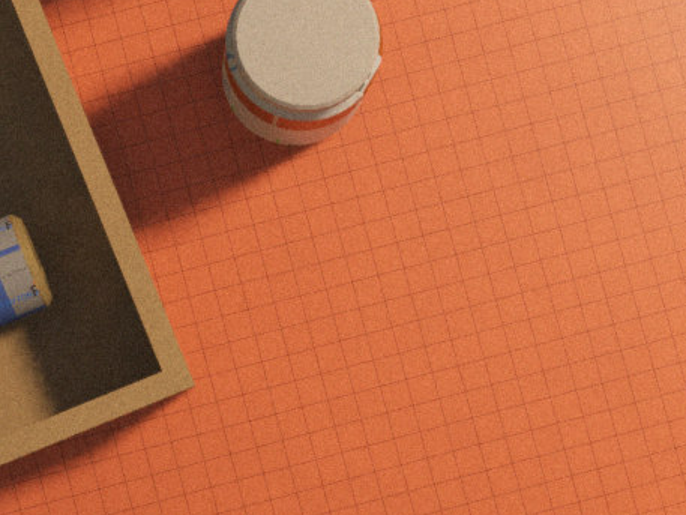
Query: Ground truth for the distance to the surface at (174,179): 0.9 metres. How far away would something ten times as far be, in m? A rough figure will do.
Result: 9 metres
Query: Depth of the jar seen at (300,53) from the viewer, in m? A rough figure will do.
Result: 0.81 metres
